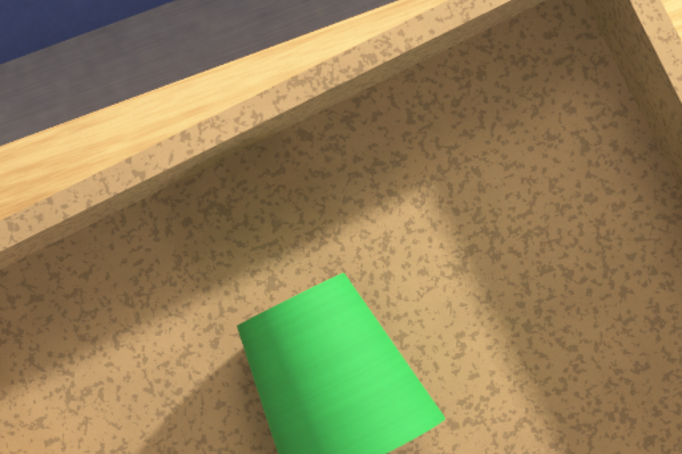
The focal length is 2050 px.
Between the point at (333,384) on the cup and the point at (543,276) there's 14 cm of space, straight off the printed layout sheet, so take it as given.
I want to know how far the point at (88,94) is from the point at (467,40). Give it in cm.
89.1
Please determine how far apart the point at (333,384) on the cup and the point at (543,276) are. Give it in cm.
14
